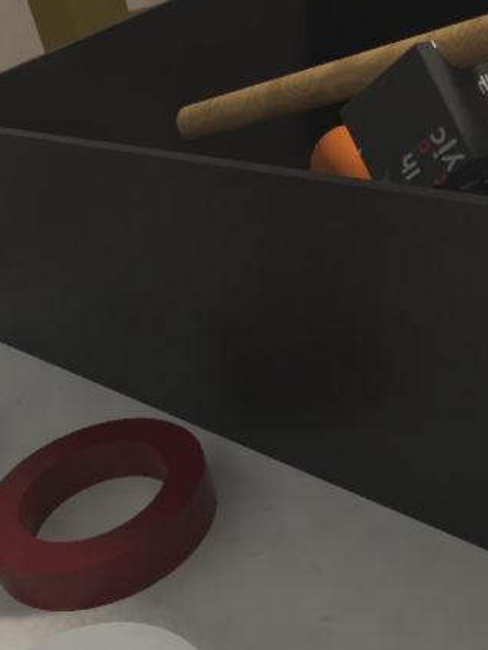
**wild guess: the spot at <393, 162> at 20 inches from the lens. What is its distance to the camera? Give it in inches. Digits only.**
23.2

